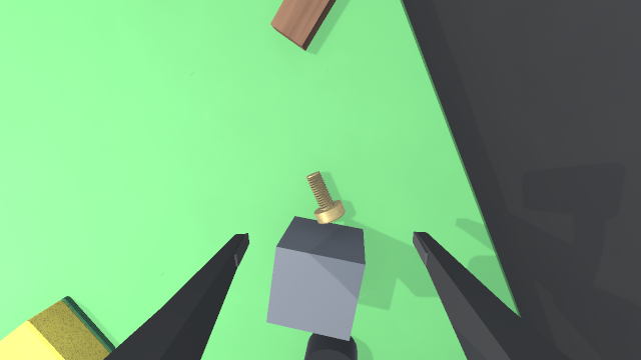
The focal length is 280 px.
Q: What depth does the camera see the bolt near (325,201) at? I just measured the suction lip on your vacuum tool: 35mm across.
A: 210mm
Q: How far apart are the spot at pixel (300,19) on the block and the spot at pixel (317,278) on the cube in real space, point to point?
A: 170mm
